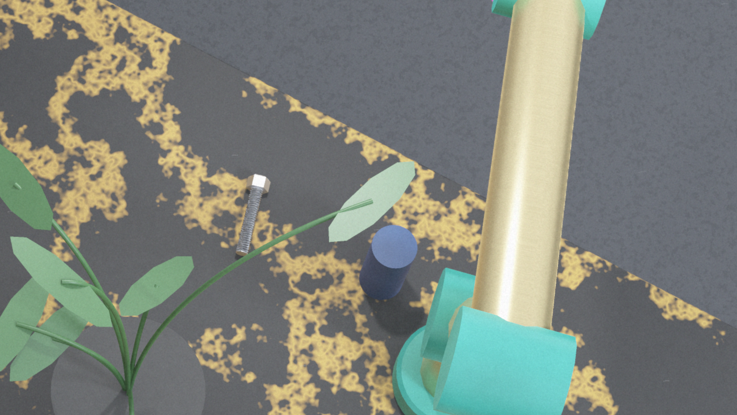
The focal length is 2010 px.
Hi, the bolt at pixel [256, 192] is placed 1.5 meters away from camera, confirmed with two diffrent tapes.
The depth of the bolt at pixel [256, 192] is 1.5 meters.
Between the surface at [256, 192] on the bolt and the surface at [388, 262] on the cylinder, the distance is 0.13 meters.
